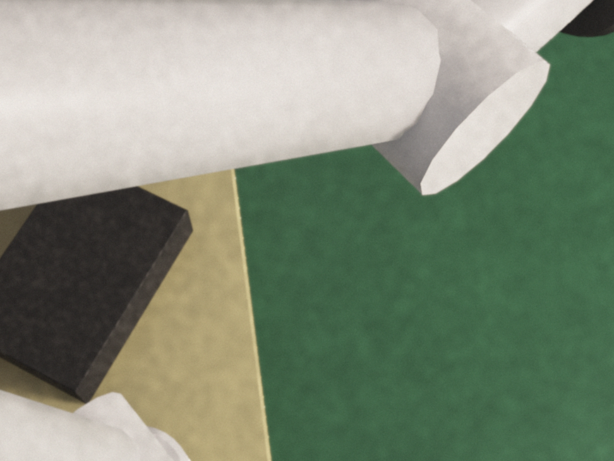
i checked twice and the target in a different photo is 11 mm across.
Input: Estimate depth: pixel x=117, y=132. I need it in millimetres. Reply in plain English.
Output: Relative to the camera, pixel x=117, y=132 sits at a depth of 173 mm.
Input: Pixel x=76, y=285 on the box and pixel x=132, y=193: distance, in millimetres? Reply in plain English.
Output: A string stretched from pixel x=76, y=285 on the box to pixel x=132, y=193 would measure 73 mm.
